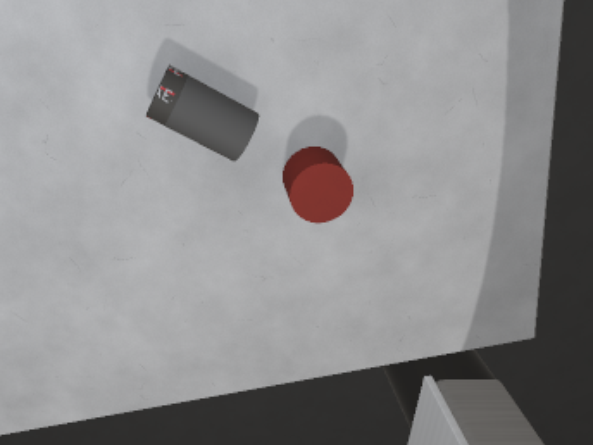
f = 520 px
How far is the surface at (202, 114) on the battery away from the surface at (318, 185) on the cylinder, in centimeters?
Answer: About 8.3 centimeters apart.
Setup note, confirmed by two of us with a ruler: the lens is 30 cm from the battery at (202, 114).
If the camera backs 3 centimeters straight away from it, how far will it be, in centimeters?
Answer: Going by the figure you gave, it's 33 centimeters.
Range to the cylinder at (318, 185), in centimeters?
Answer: Depth: 32.8 centimeters.
